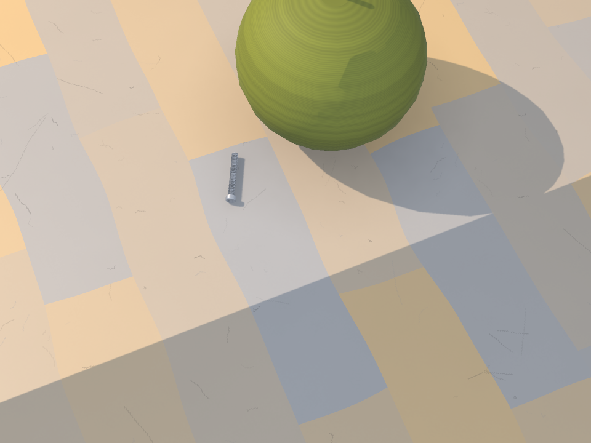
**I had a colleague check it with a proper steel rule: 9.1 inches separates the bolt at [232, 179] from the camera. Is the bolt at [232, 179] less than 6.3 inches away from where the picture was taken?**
no

